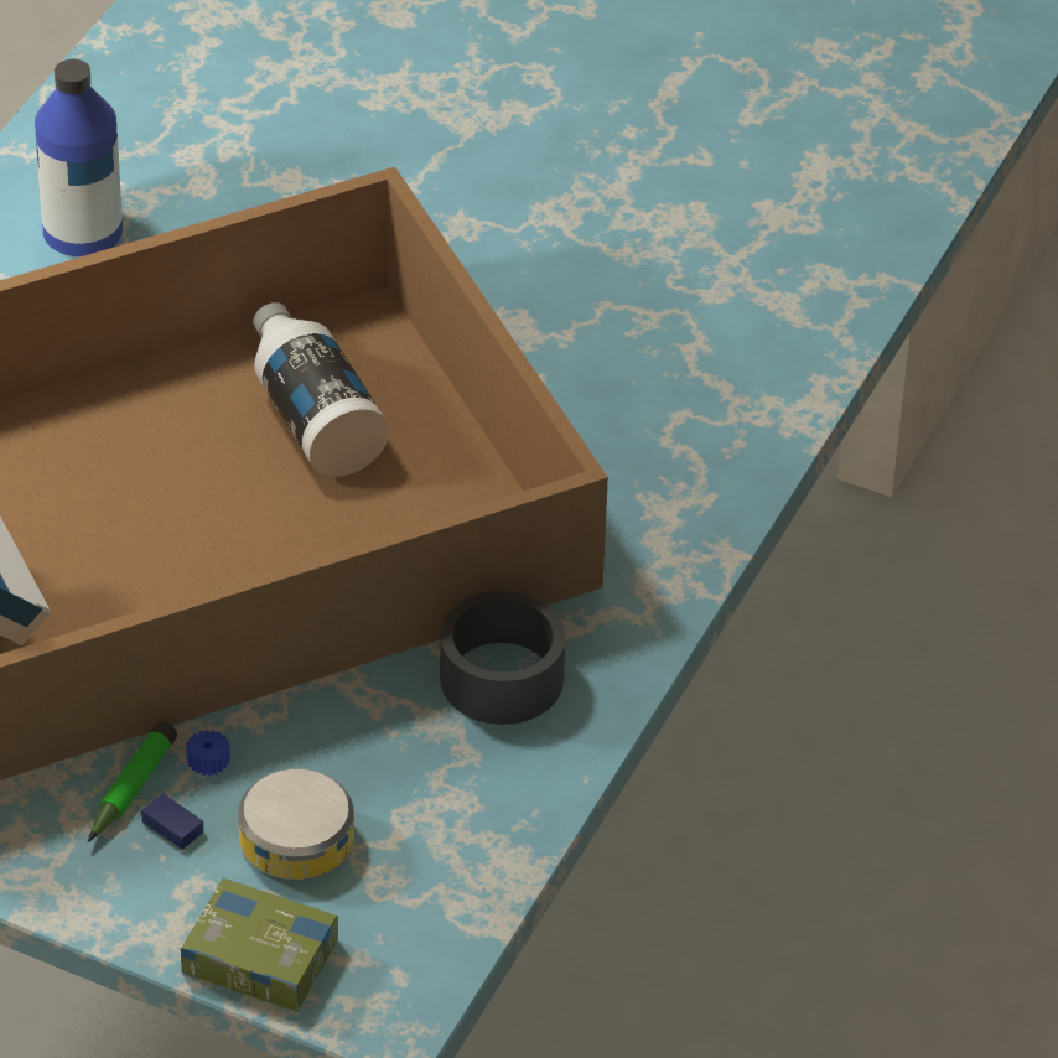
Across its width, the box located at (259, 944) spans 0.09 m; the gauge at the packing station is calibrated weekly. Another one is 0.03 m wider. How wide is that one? 0.12 m
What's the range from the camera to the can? 3 m
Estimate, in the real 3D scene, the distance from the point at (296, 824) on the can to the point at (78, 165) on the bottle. 0.65 m
